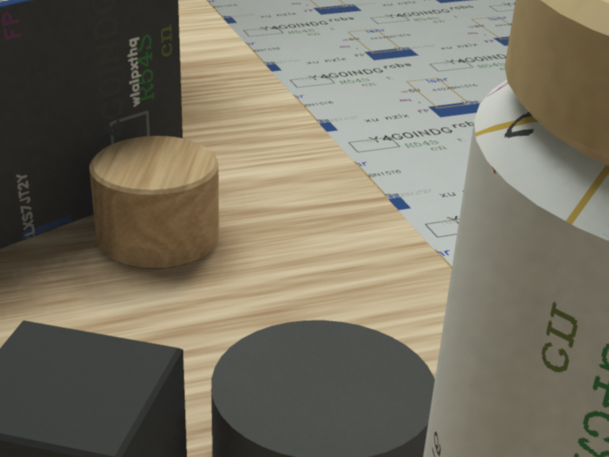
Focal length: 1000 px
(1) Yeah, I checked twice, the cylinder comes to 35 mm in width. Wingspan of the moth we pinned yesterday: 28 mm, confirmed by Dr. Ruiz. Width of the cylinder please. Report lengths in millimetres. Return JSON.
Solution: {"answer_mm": 35}
